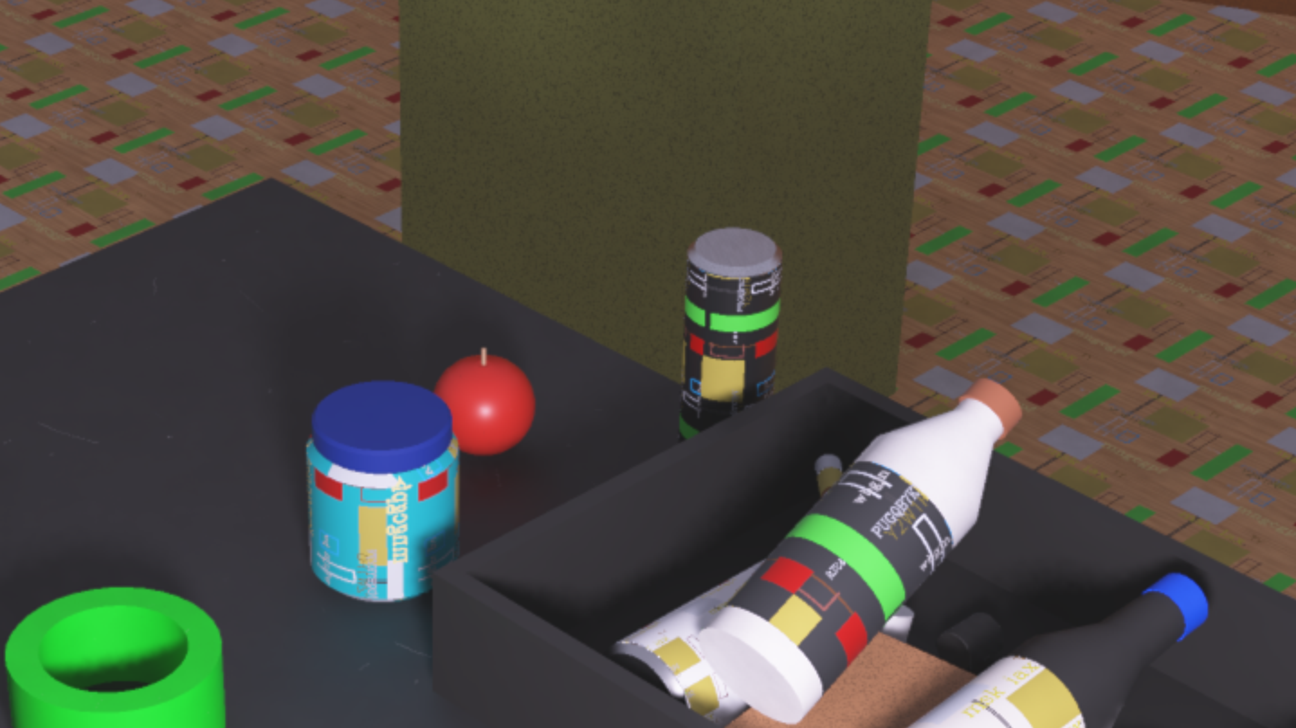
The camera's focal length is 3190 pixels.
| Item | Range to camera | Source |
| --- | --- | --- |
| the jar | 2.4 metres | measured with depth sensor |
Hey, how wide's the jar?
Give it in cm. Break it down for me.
Depth ≈ 240.0 cm (as stated)
Opposite edges: (309, 491), (456, 491)
Span in pixels = 456 − 309 = 147 px
True span = depth × span in pixels ÷ focal length = 240.0 × 147 ÷ 3190 = 11.1 cm
